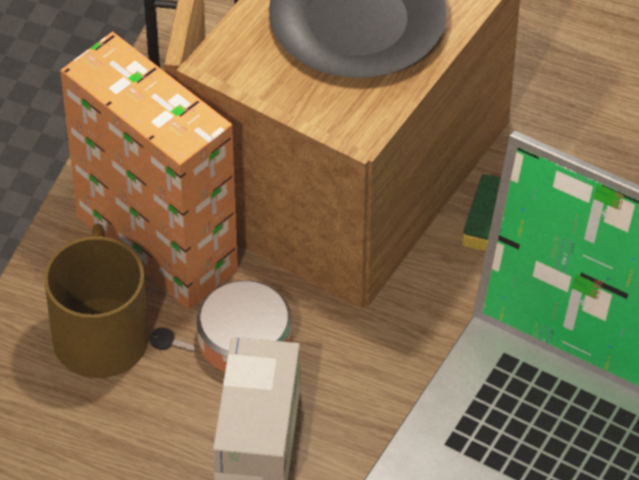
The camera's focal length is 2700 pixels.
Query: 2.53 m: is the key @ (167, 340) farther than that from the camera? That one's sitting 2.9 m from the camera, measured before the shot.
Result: Yes.
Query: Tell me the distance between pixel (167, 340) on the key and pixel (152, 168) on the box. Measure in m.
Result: 0.22 m.
